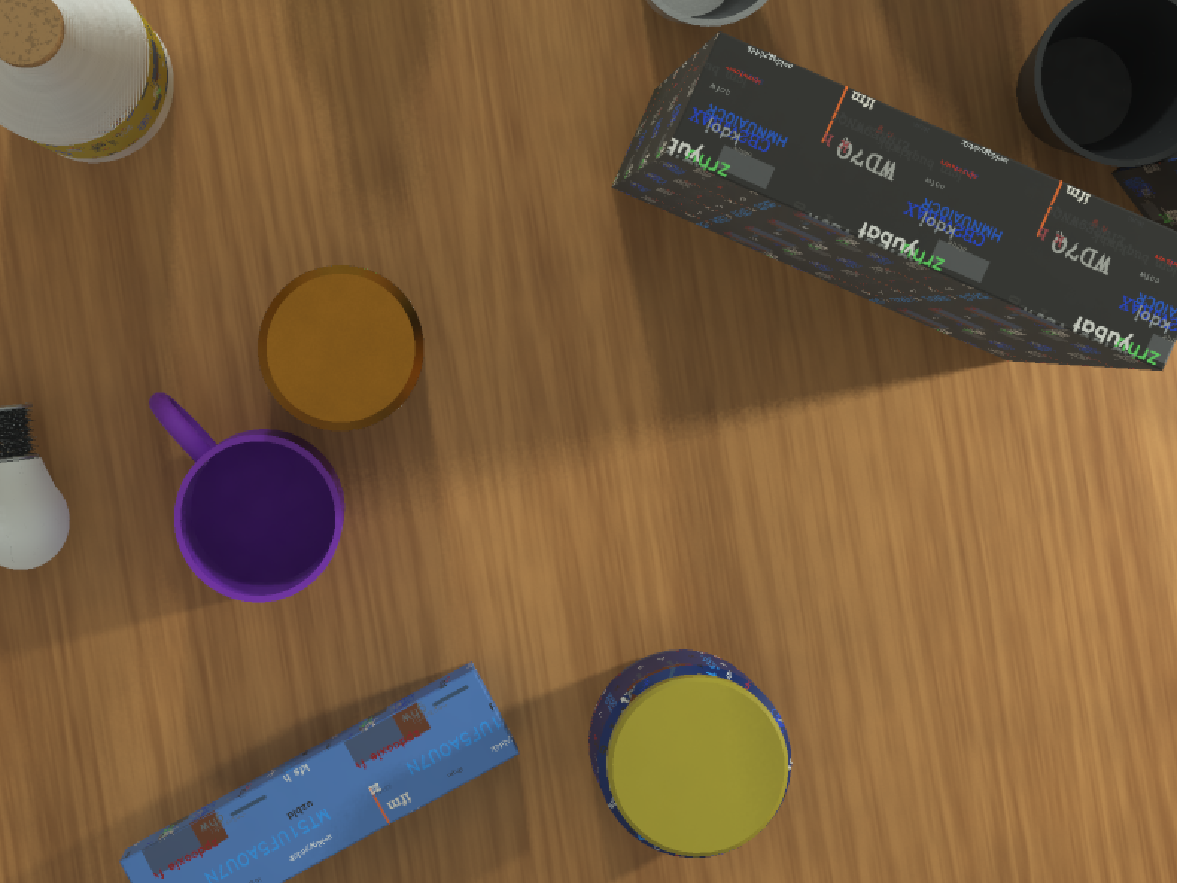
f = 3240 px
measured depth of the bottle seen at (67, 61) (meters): 1.3
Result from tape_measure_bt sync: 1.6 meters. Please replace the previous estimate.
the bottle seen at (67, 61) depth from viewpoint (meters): 1.6
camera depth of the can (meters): 1.8
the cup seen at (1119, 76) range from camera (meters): 1.9
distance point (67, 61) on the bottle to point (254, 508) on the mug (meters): 0.4
